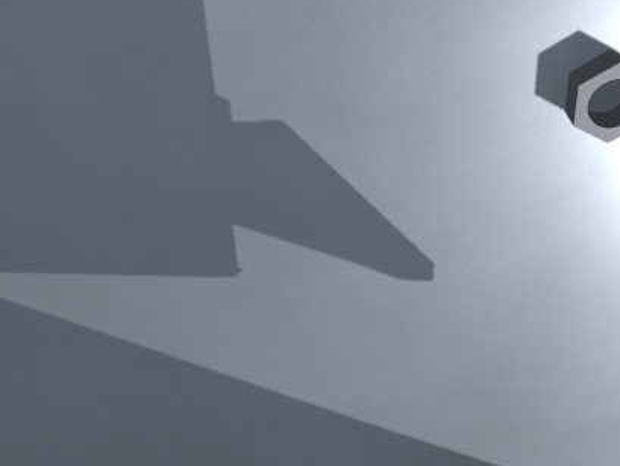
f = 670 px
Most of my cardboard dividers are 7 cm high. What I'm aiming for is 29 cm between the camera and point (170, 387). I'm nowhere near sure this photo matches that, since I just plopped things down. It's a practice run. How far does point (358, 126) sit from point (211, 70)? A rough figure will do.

3 cm.

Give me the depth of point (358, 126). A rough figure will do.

13 cm.

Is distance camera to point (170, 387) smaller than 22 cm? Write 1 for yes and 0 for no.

1

